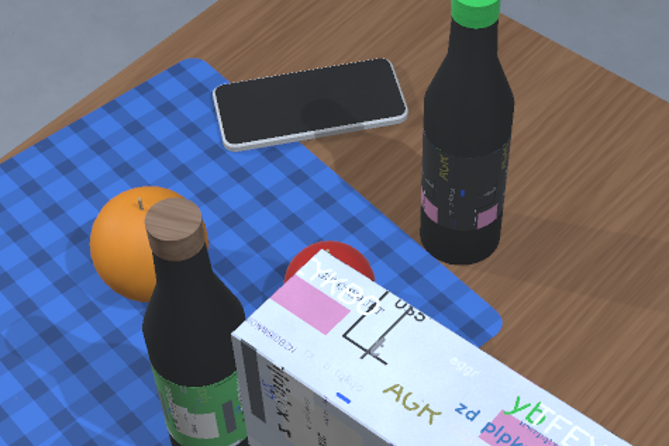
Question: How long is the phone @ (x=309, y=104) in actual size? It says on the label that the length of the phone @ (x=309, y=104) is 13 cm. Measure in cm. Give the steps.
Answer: Actual size ≈ 13.0 cm (from the question)
There's nothing to calculate: the length is 13.0 cm.
